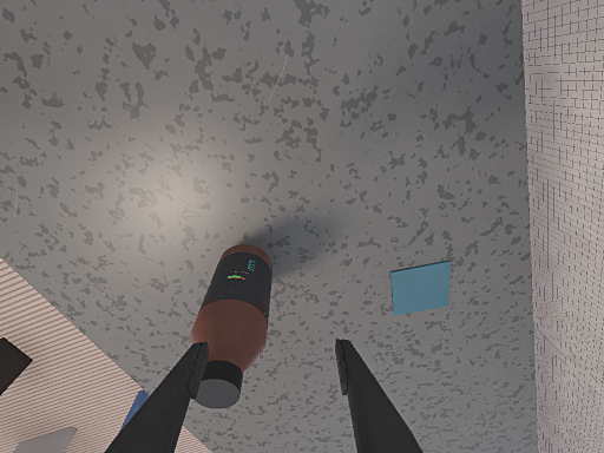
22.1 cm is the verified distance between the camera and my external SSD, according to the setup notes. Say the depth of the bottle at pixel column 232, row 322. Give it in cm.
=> 19.9
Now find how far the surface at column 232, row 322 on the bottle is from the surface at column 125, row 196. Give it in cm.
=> 15.9
